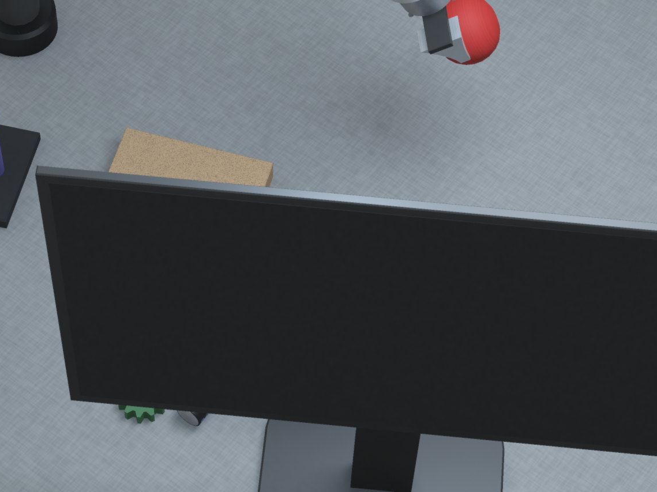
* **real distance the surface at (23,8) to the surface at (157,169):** 0.23 m
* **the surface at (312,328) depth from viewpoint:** 1.52 m
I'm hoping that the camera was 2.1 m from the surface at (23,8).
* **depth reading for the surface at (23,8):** 1.99 m
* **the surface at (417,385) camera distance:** 1.58 m
